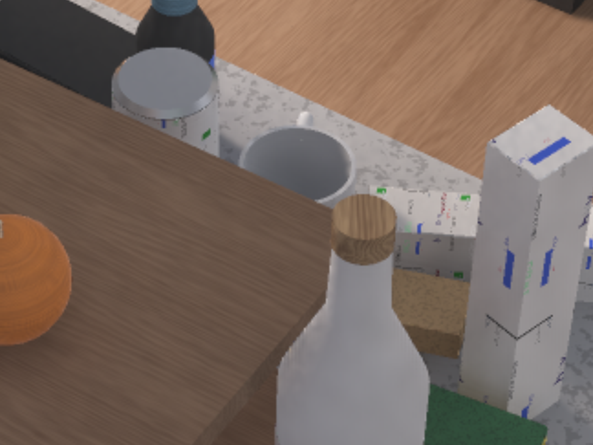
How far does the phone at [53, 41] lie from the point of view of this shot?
1584mm
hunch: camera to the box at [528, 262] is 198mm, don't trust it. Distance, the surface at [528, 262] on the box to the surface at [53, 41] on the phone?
476mm
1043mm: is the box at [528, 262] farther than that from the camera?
Yes
